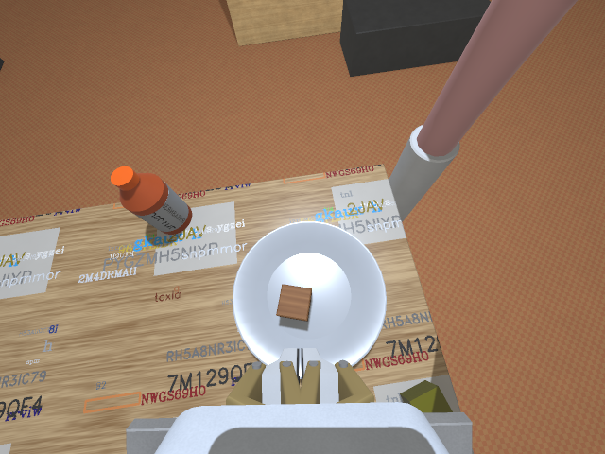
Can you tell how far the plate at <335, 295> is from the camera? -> It's about 40.1 centimeters away.
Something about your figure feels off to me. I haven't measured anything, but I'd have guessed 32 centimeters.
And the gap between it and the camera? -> 40.1 centimeters, roughly.
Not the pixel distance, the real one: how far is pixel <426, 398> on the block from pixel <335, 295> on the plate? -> They're about 16.8 centimeters apart.
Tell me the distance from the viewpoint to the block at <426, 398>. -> I'd estimate 31.5 centimeters.
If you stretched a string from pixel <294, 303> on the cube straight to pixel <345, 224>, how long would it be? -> Around 16.6 centimeters.
